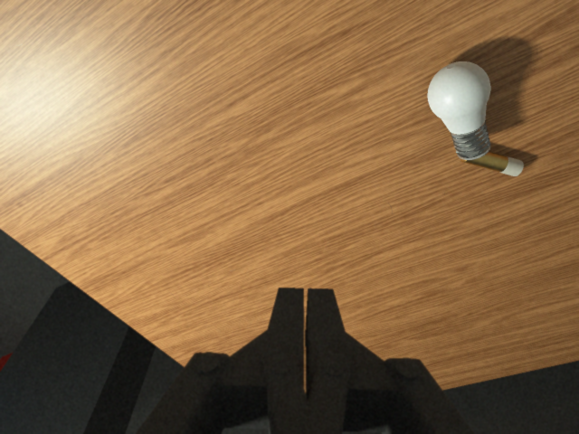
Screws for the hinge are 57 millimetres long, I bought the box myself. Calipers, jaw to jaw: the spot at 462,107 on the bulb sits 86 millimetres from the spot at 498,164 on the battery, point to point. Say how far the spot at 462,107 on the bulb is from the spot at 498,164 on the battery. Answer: 86 millimetres
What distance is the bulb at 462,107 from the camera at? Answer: about 270 millimetres
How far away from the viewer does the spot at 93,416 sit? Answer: about 1023 millimetres
